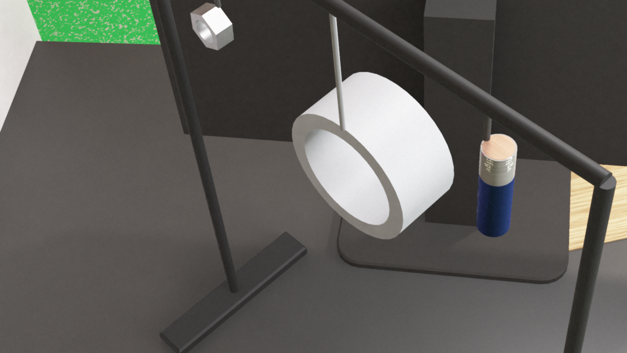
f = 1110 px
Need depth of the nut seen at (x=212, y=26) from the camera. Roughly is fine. 0.7 m.
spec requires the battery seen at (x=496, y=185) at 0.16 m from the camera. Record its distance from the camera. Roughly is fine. 0.57 m.
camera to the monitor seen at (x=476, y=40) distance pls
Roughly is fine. 0.88 m.
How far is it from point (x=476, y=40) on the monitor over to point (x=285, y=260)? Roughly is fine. 0.31 m.
